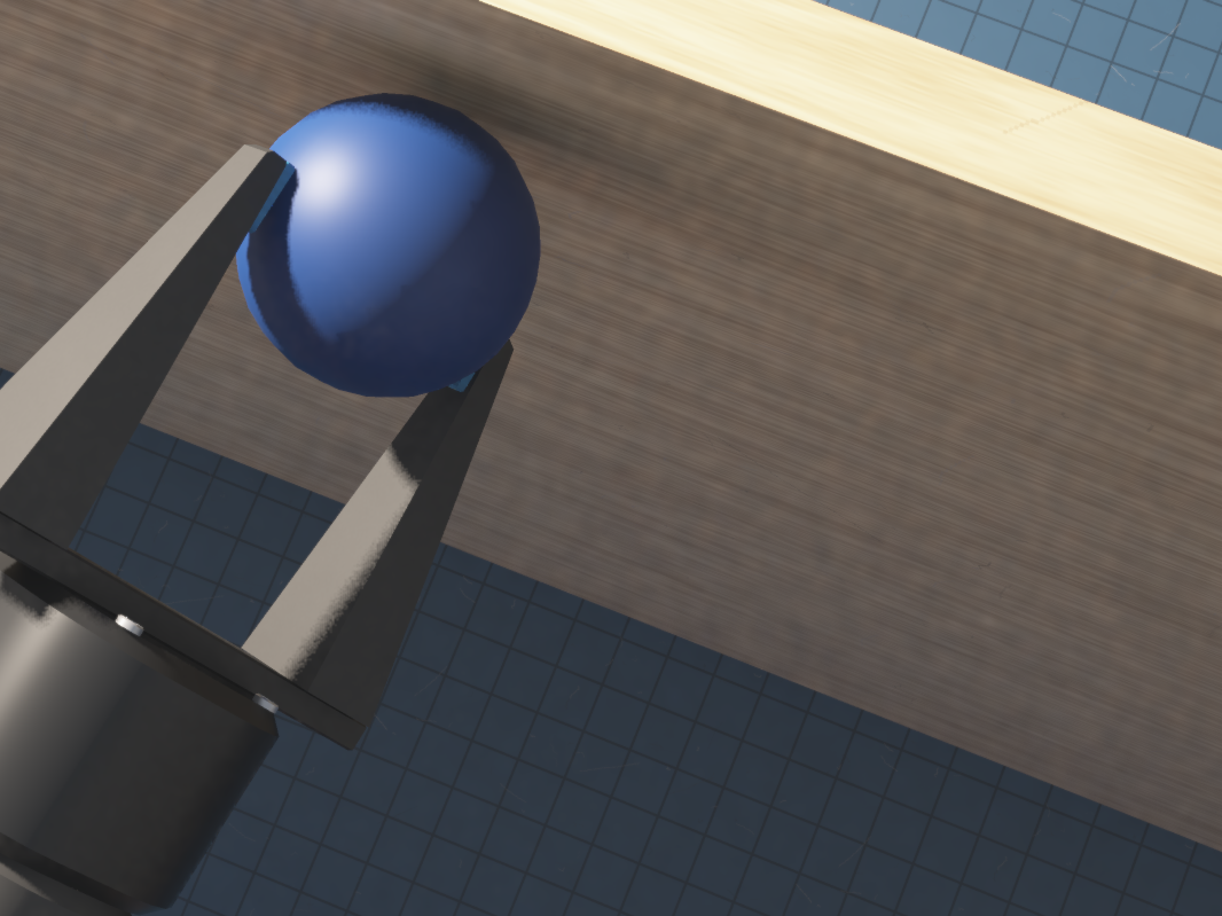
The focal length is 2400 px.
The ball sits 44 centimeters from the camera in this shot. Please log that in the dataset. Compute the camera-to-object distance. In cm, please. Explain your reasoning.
Distance ≈ 44.0 cm (from the question)
Answer: 44.0 cm
